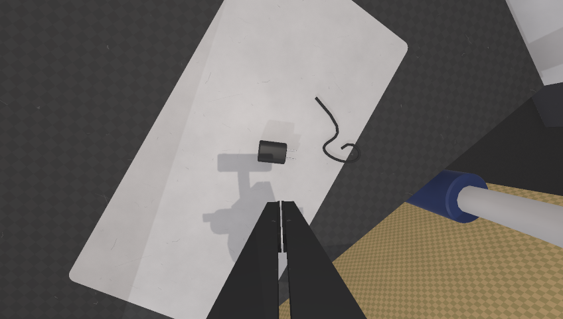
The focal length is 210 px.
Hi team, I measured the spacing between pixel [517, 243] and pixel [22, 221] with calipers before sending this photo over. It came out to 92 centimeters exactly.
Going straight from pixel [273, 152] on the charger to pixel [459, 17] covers 39.7 centimeters.
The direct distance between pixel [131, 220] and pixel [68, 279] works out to 11.6 centimeters.
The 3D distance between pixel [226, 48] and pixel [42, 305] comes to 44.4 centimeters.
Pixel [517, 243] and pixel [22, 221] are 92 centimeters apart.
